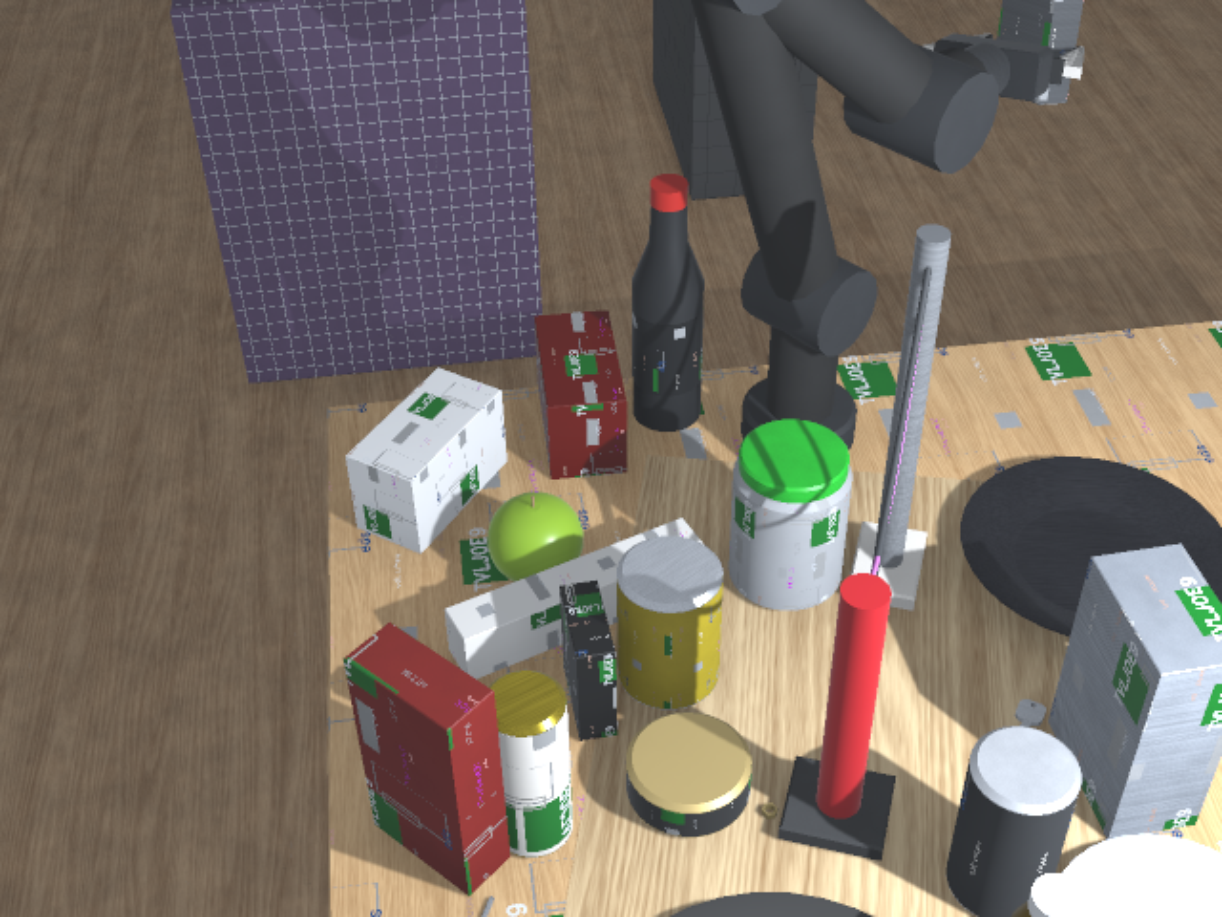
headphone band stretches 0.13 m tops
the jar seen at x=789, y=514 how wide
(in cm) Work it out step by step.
Distance ≈ 116.4 cm
Edges: (731, 508), (847, 521)
Apparent size = √((847 - 731)² + (521 - 508)²) = 117 px
Focal length ≈ 1580 px
Actual size = distance × apparent size / focal length = 116.4 × 117 / 1580 = 8.6 cm
